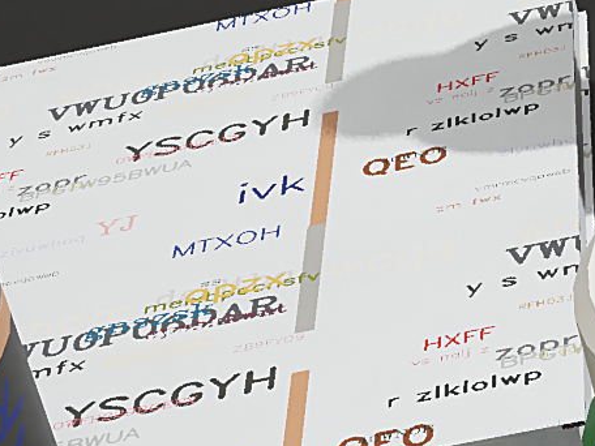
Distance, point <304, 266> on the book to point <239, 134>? About 6 centimetres, straight-line.
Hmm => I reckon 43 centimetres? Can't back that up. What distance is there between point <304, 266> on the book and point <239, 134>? Around 6 centimetres.
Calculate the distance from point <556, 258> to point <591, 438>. I get 22 centimetres.
